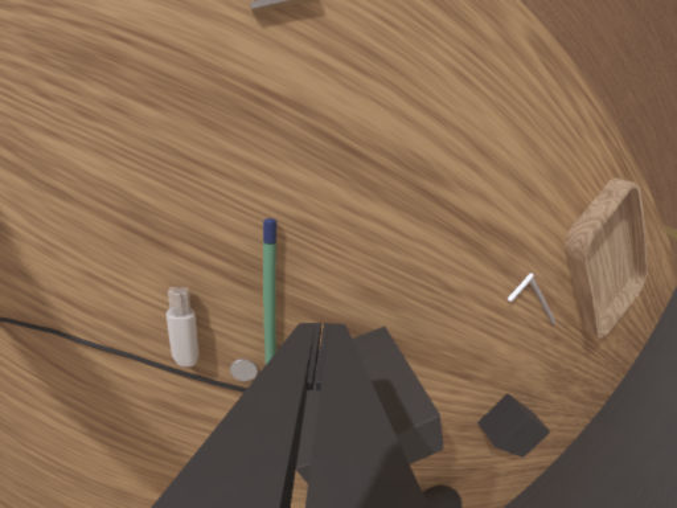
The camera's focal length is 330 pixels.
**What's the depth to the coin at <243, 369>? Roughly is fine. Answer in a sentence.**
The coin at <243, 369> is at a depth of 0.21m.

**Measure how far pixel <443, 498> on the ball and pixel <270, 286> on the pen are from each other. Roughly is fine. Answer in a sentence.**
Taking depth into account, pixel <443, 498> on the ball and pixel <270, 286> on the pen are 0.33m apart.

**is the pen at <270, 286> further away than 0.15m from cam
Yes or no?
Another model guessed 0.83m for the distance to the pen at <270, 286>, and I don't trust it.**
Yes

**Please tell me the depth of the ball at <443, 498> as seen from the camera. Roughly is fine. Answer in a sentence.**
The depth at the ball at <443, 498> is 0.29m.

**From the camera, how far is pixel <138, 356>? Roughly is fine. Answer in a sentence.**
The distance from the camera to pixel <138, 356> is 0.19m.

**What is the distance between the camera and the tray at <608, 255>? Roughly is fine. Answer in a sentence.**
The tray at <608, 255> sits 0.25m from the camera.

